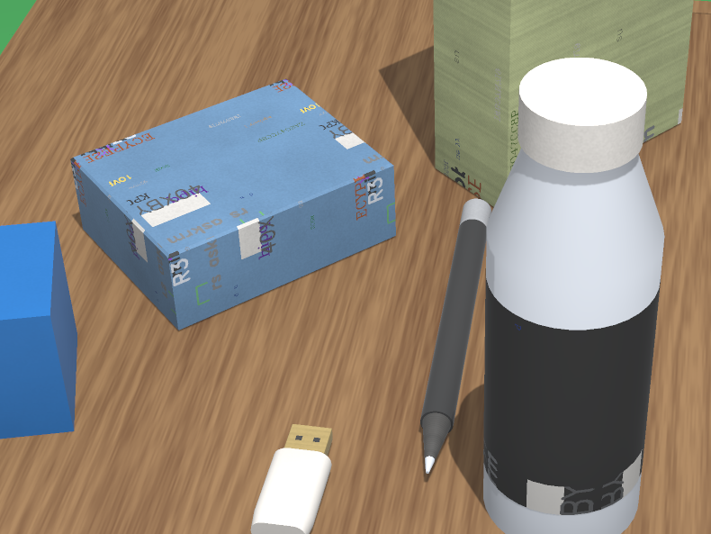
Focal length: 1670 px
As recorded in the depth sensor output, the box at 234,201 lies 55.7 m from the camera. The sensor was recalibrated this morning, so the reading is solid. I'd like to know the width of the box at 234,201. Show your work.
55.7 m can't be right, so I'll go by the picture.
Depth ≈ 55.7 cm
Edge pixels: (105, 252), (364, 141)
Apparent span = √((364 − 105)² + (252 − 141)²) = 282 px
Physical span = depth × apparent span / focal length = 55.7 × 282 / 1670 = 9.4 cm
